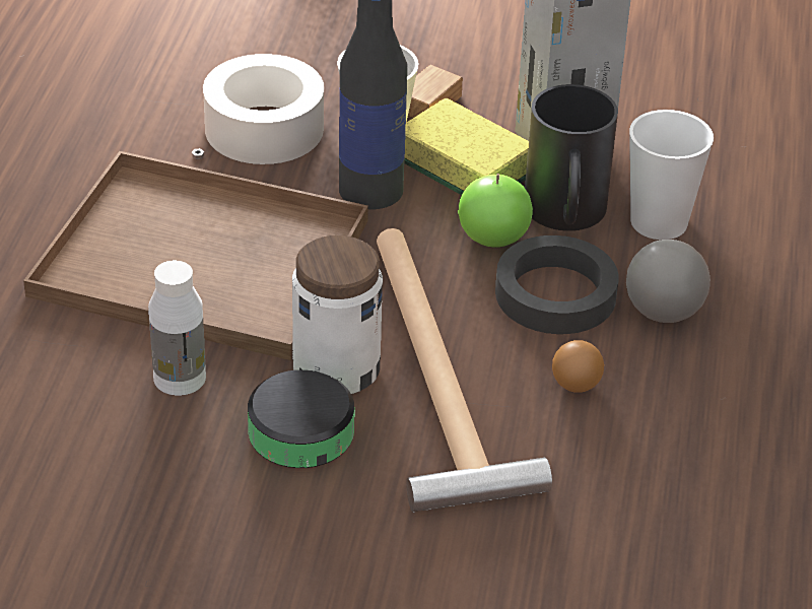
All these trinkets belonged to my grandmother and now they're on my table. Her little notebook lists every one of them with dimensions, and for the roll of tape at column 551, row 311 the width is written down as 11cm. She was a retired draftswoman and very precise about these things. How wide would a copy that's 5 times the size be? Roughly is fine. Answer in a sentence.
That comes to 55cm.

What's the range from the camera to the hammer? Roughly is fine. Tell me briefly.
169cm.

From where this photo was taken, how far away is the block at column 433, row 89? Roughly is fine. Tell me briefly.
204cm from the camera.

